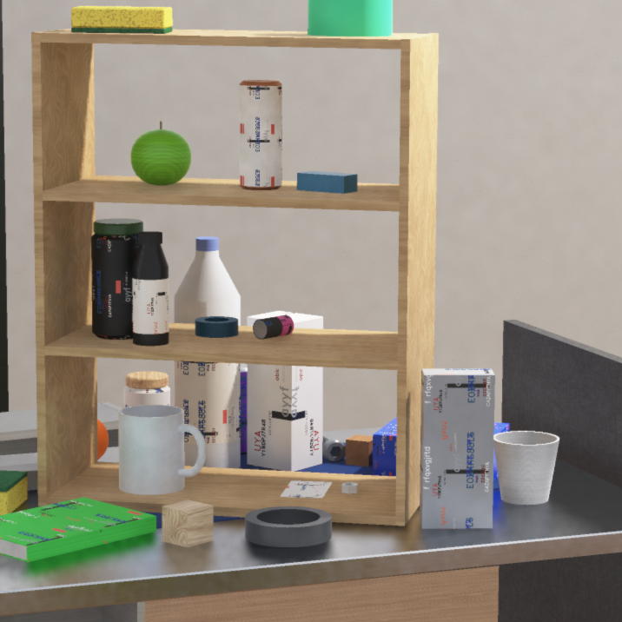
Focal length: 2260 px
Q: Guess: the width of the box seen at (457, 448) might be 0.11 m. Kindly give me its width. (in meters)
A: I'd put it at 0.09 m.
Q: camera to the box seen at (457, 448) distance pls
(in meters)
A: The depth is 2.73 m.
